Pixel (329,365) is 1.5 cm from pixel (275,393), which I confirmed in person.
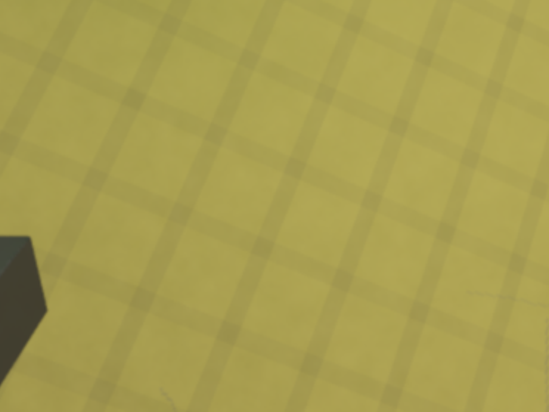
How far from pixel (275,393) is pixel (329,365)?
1.5 cm
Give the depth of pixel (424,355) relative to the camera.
17.1 cm
